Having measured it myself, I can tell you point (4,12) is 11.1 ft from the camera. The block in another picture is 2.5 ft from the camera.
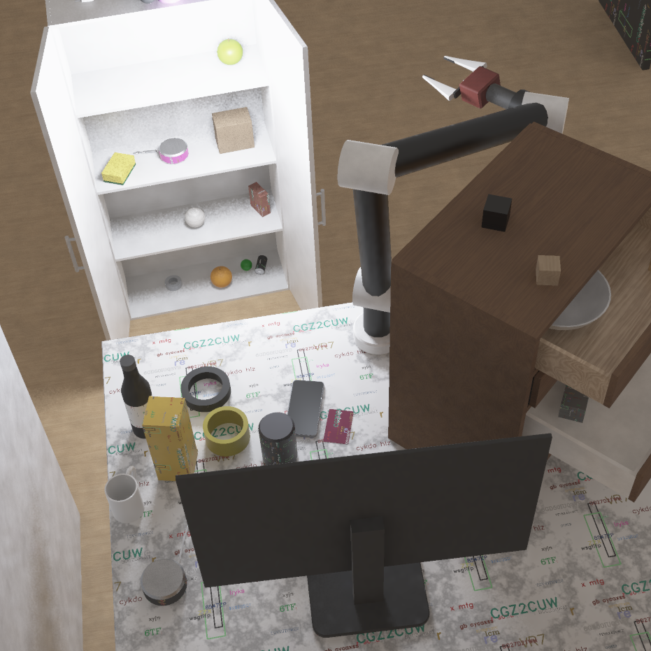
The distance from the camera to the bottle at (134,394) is 5.1 ft.
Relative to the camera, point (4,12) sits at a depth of 11.1 ft.
